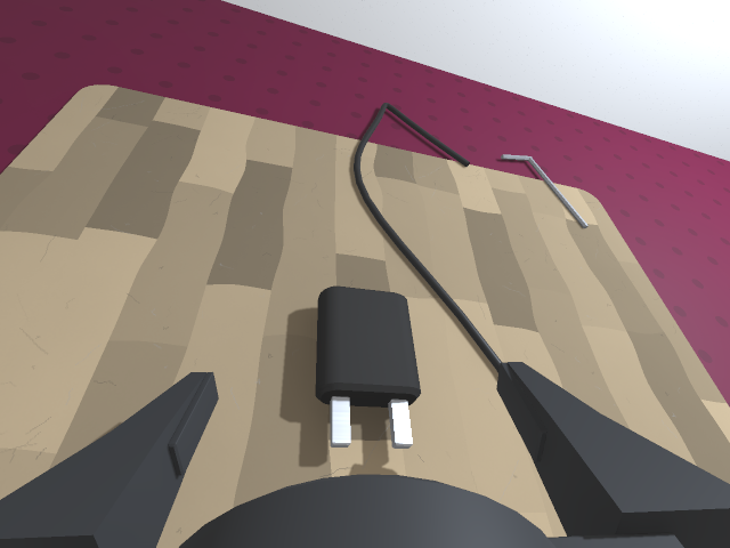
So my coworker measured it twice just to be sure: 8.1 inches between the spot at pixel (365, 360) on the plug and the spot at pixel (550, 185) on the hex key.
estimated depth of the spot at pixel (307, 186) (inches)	7.9
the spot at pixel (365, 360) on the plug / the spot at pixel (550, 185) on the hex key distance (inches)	8.1
